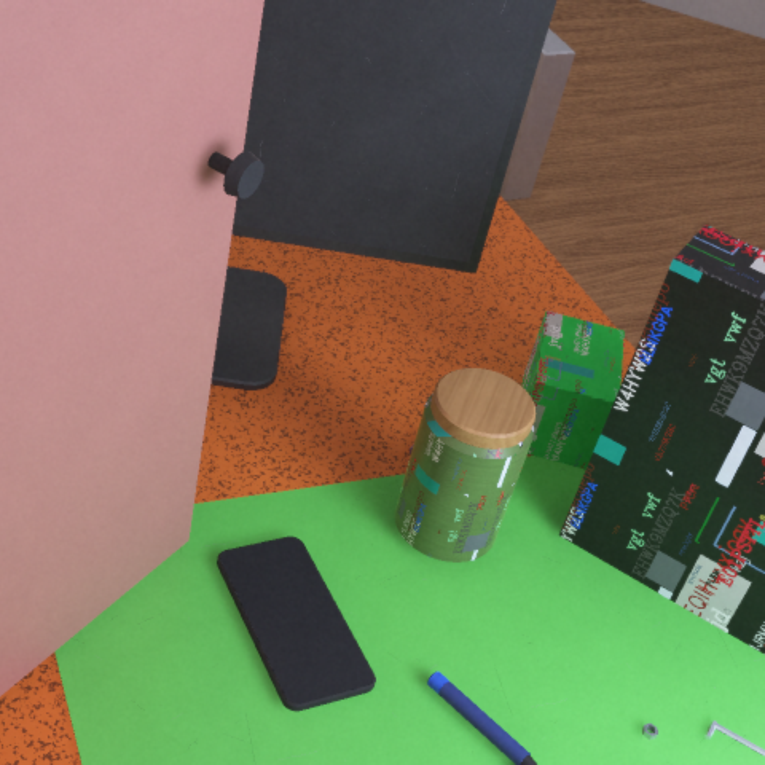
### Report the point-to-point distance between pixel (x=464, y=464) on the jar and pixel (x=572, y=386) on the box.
18.3 cm.

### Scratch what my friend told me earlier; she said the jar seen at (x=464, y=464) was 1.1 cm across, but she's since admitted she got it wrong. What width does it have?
8 cm.

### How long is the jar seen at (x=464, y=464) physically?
15.4 cm.

